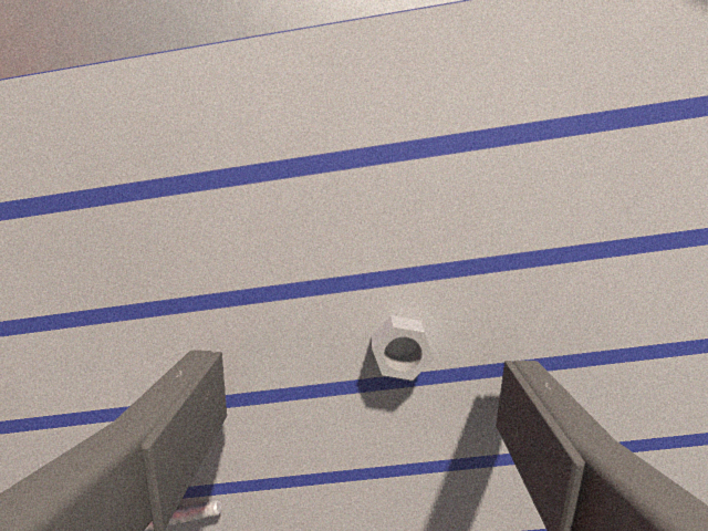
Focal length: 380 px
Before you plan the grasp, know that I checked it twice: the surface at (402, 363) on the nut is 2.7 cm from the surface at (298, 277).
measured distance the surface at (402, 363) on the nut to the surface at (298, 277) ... 2.7 cm.
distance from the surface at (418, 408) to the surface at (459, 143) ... 5.5 cm.
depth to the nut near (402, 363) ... 7.7 cm.
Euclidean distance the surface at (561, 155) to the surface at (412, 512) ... 8.5 cm.
